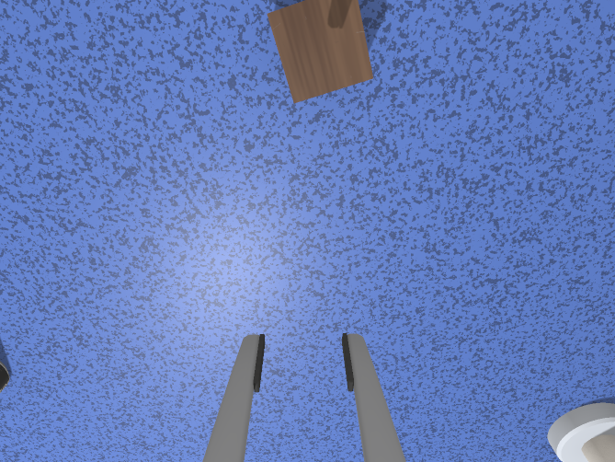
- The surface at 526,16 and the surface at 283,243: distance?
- 0.223 metres
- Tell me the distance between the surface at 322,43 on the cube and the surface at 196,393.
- 0.351 metres
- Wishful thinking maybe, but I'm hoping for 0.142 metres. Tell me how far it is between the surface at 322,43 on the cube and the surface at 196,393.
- 0.351 metres
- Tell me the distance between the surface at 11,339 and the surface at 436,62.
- 0.429 metres
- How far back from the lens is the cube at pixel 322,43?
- 0.191 metres
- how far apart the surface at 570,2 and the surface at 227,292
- 0.316 metres
